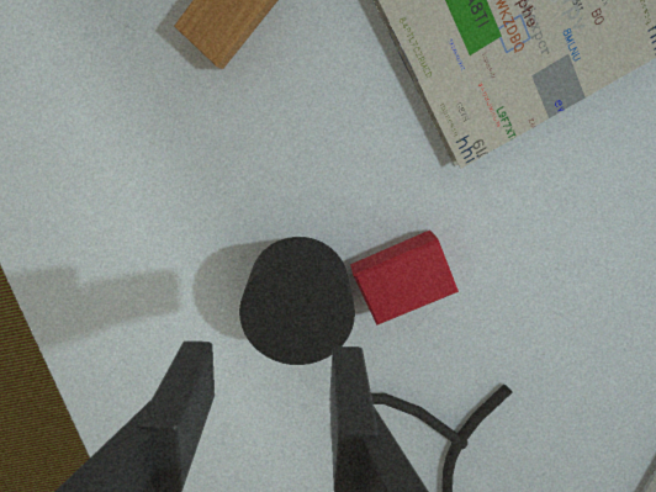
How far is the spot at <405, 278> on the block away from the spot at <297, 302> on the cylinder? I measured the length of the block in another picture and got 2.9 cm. around 5.5 cm
